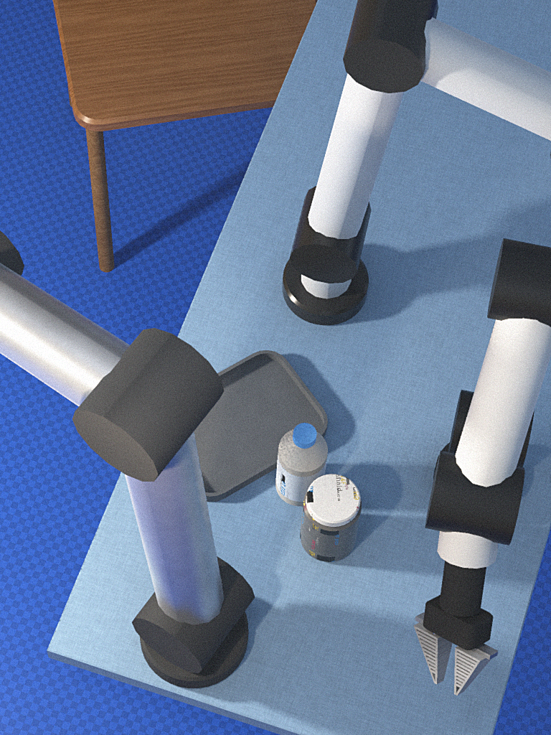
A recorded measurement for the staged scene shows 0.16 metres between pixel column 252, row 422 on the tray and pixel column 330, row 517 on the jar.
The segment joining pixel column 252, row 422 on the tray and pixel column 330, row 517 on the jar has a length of 0.16 metres.
